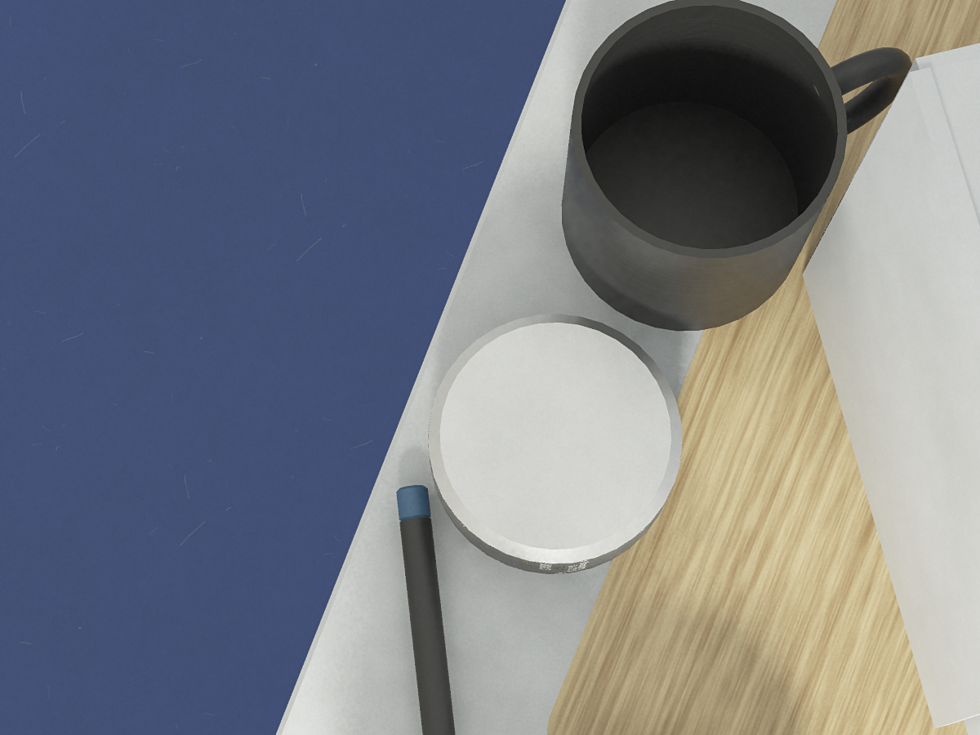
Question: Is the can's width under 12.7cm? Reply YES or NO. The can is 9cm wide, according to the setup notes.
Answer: YES.

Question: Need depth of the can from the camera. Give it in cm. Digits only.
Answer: 78.9

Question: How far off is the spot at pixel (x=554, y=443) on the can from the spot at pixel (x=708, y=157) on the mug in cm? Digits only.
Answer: 13.6

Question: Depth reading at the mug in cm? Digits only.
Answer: 84.8

